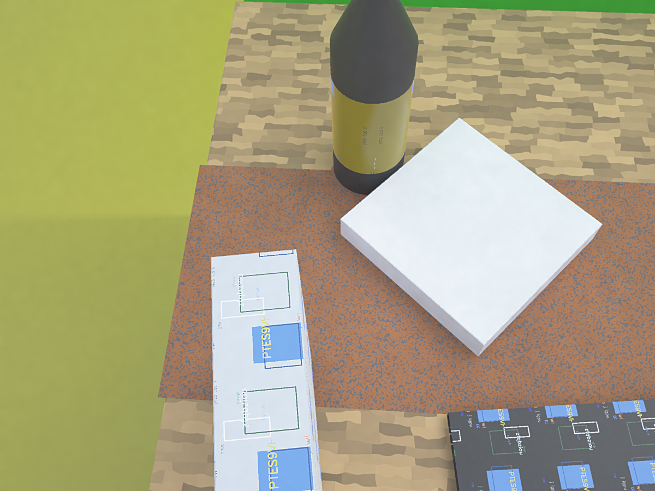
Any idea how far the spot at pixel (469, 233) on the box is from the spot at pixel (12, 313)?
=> 112.9 cm.
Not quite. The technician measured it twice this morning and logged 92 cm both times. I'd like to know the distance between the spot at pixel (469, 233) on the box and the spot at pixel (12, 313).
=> 92 cm.
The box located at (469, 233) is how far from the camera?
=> 55.6 cm.
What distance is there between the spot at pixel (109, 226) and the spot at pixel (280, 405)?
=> 101 cm.
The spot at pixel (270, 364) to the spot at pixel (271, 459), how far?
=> 4.6 cm.
